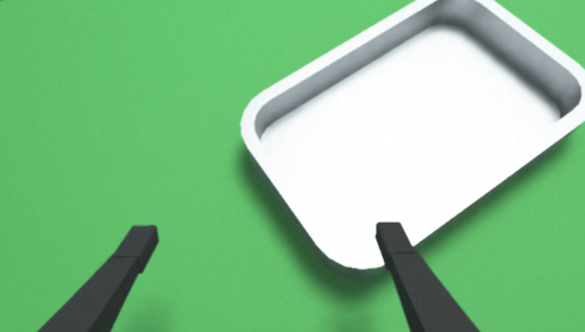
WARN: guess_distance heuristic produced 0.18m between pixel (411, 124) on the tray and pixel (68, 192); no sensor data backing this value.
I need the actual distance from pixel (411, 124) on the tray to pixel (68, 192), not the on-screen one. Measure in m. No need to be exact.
0.2
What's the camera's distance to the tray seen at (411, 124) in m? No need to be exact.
0.24
